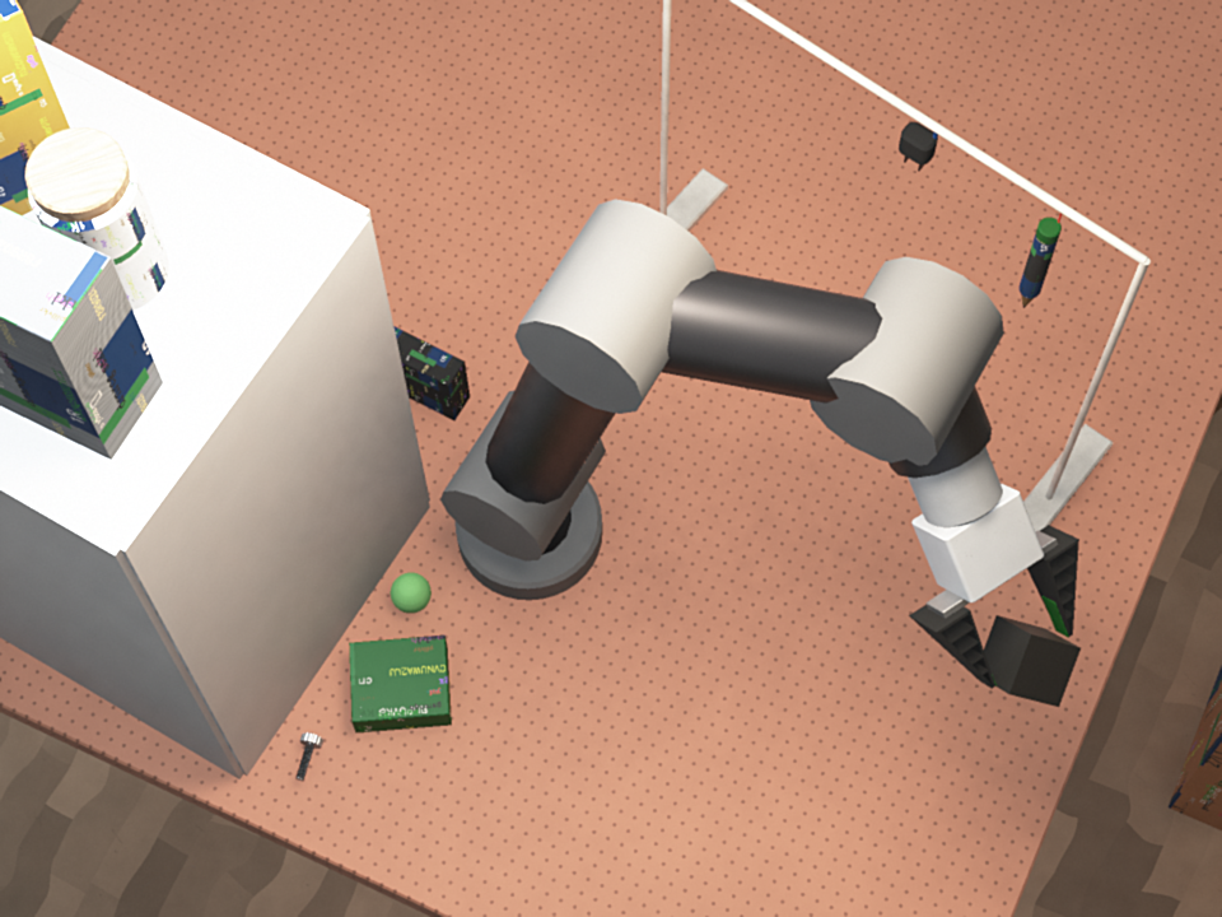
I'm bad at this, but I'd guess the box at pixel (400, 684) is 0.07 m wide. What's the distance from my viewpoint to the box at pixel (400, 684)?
1.85 m from the camera.

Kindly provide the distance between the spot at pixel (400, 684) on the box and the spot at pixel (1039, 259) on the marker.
I'd say 0.63 m.

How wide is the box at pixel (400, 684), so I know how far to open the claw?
It's about 0.08 m across.

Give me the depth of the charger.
The depth is 1.63 m.

